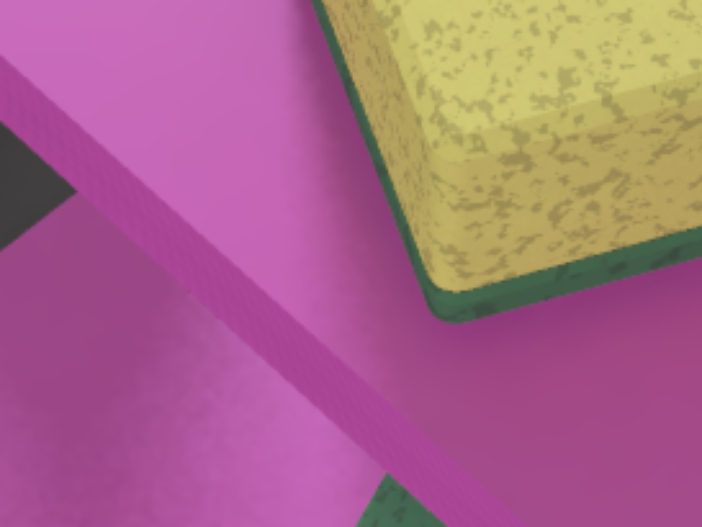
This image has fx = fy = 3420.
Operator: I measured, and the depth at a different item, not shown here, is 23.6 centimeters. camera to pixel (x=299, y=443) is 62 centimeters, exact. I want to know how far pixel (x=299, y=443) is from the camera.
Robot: The camera is 62 centimeters from pixel (x=299, y=443).
